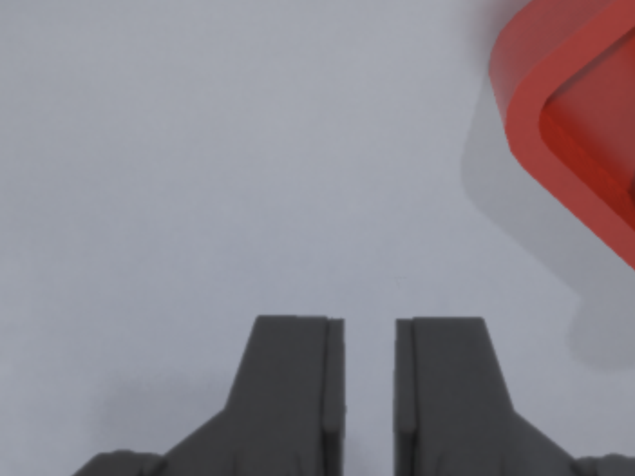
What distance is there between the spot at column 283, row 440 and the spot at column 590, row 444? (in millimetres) Measured point to point, the spot at column 283, row 440 and the spot at column 590, row 444 are 241 mm apart.
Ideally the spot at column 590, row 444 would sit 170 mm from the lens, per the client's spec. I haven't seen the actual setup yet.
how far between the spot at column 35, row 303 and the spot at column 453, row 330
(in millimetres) The 3D distance between the spot at column 35, row 303 and the spot at column 453, row 330 comes to 193 mm.
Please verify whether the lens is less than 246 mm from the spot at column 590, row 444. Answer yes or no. No.
